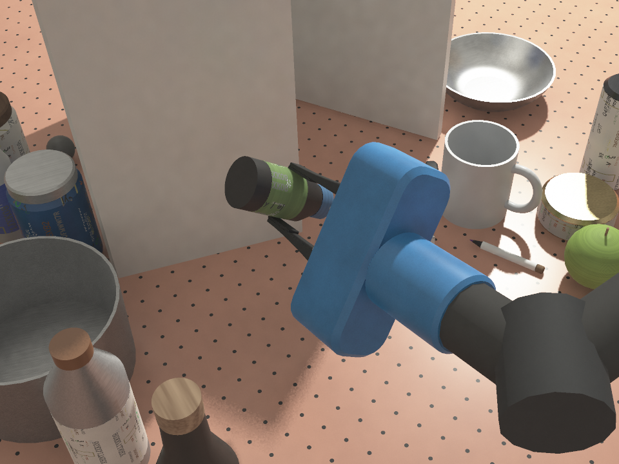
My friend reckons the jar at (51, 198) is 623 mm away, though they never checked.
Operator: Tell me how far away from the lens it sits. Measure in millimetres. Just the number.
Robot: 796
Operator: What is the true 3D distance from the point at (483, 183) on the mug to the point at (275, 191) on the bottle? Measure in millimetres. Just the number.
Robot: 290
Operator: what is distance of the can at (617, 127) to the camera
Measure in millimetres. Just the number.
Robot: 877
